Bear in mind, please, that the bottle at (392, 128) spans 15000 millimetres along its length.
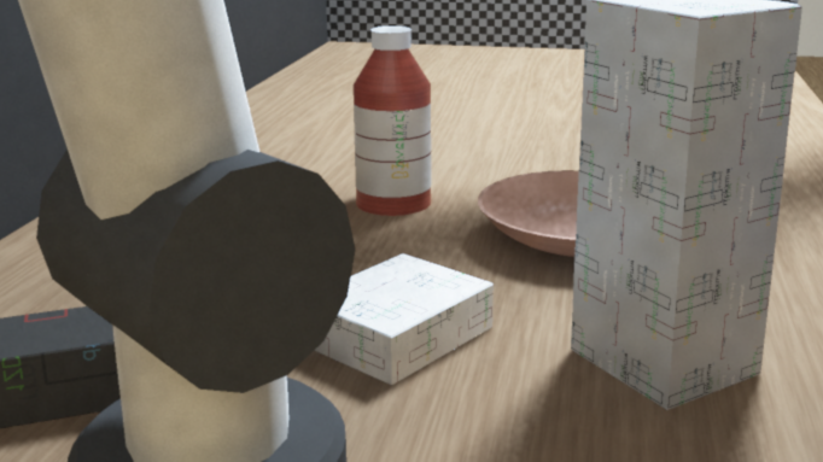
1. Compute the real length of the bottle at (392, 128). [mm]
That 15000 millimetres doesn't fit this picture. I'd estimate 143 millimetres.
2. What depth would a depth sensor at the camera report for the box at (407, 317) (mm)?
514 millimetres.
